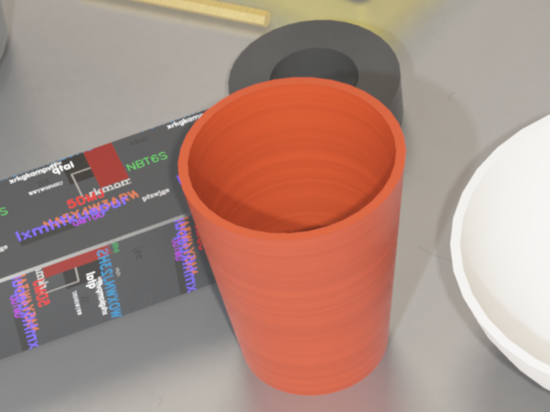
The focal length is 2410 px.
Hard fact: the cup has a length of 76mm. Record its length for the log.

76mm

